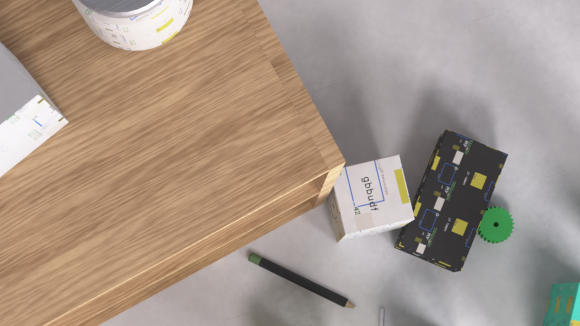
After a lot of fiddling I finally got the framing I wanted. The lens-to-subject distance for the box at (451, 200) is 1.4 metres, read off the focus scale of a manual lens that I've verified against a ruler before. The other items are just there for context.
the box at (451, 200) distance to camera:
1.4 metres
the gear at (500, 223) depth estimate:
1.4 metres
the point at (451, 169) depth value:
1.4 metres
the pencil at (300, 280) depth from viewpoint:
1.4 metres
